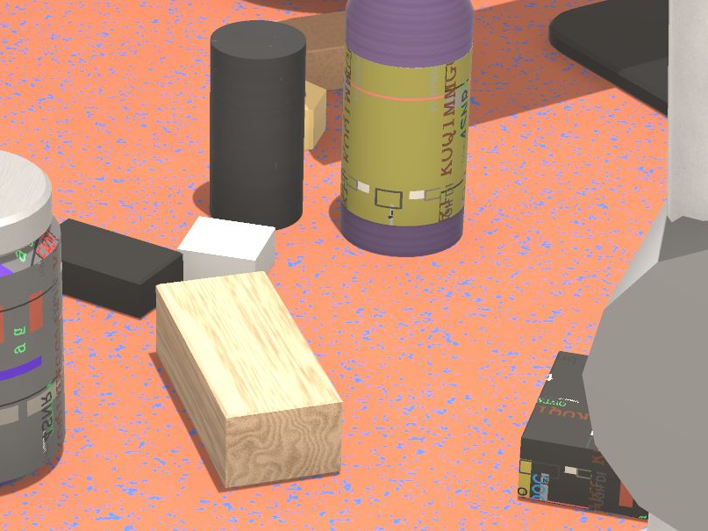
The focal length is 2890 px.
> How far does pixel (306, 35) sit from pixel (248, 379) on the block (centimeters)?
34.1 cm
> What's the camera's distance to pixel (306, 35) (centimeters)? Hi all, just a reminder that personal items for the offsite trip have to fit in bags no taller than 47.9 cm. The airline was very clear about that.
138.4 cm
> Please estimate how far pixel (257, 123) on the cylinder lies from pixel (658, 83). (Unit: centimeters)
23.9 cm
